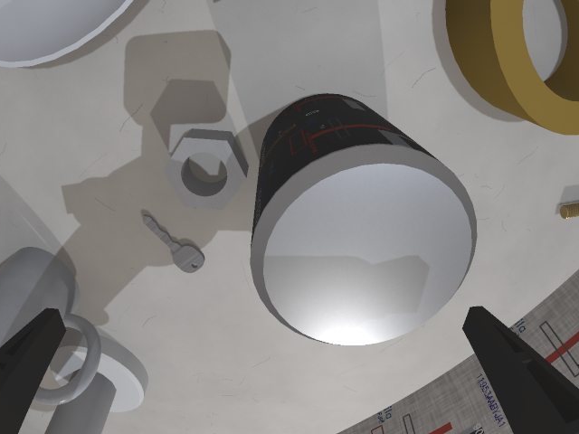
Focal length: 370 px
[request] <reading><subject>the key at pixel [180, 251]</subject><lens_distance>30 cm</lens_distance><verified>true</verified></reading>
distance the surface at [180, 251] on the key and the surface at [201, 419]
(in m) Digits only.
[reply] 0.258
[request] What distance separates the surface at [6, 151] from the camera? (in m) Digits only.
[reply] 0.255
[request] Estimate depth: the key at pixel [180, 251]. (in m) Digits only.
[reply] 0.3
